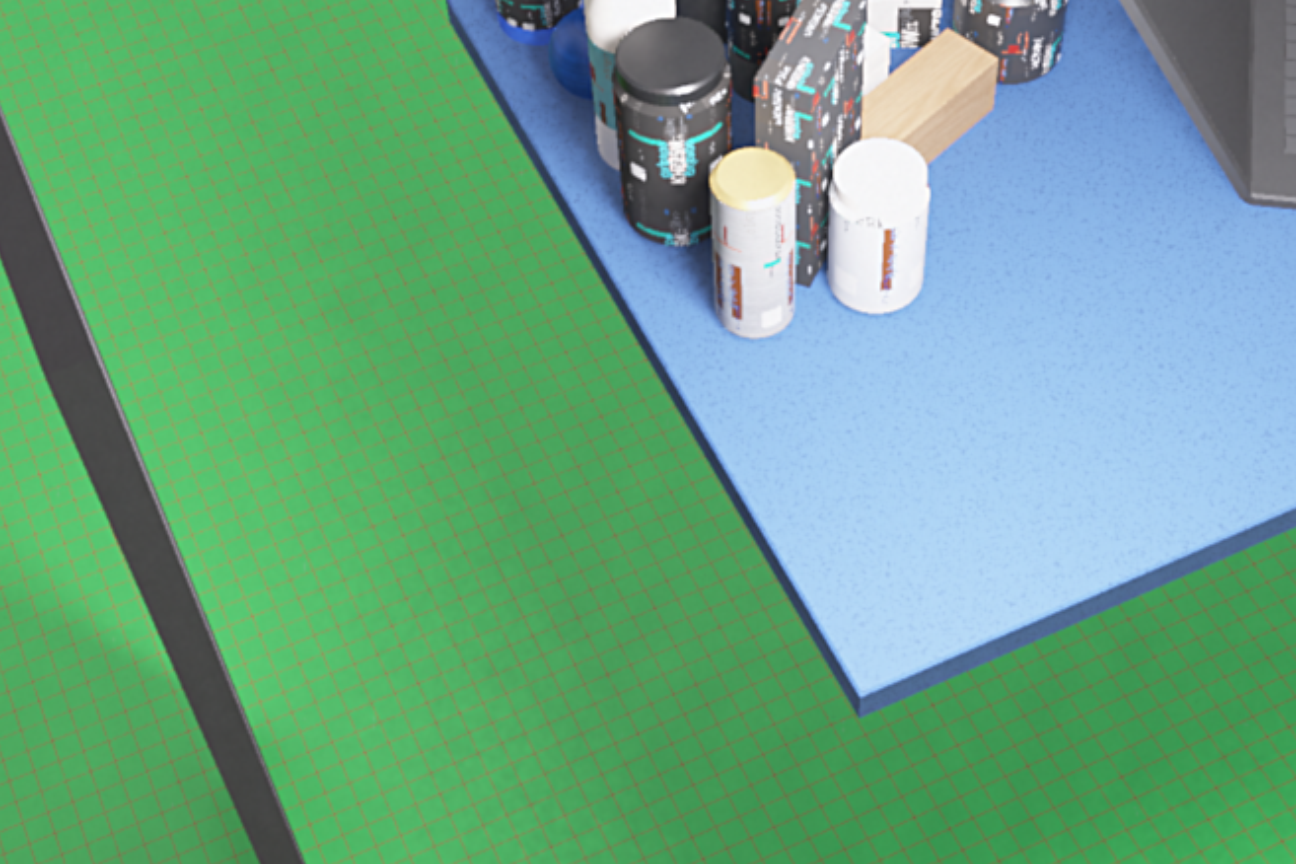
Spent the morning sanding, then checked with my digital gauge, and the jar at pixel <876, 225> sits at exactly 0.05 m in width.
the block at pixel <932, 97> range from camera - 1.23 m
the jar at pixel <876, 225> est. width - 0.05 m
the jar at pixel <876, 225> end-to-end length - 0.09 m
